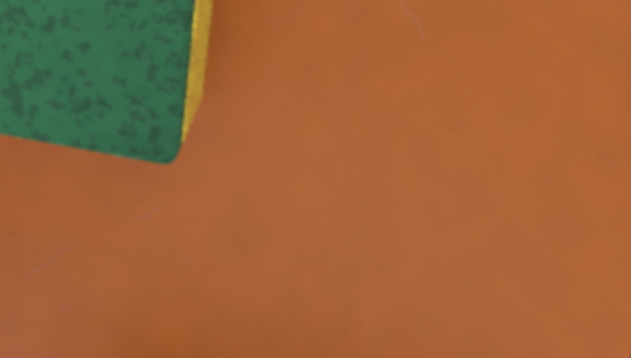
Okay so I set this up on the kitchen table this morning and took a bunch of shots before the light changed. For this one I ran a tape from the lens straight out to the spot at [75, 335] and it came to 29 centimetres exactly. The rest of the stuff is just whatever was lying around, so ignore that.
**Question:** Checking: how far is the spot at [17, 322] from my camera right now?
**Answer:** 28.9 centimetres

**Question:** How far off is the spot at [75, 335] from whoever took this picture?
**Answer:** 29 centimetres

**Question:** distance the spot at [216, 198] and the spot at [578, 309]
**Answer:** 12.5 centimetres

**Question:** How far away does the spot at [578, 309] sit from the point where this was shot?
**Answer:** 26.8 centimetres

